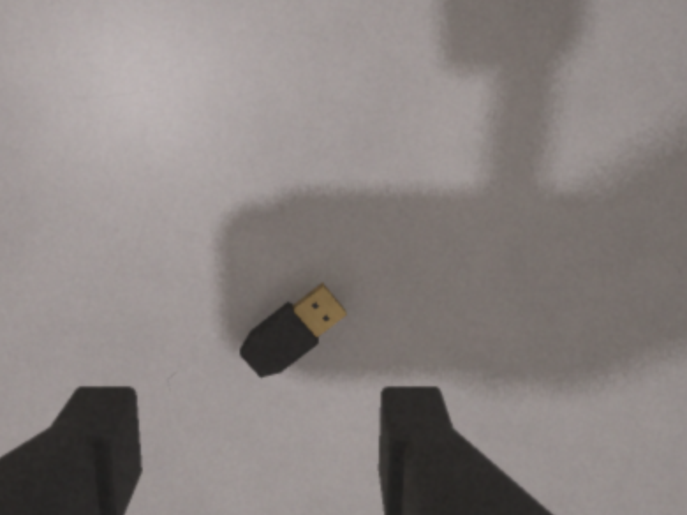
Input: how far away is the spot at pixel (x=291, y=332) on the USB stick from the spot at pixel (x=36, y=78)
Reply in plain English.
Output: Just about 10.3cm.
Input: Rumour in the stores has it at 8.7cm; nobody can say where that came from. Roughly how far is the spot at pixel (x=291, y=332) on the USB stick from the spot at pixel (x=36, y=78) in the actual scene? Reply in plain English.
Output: It comes to 10.3cm.
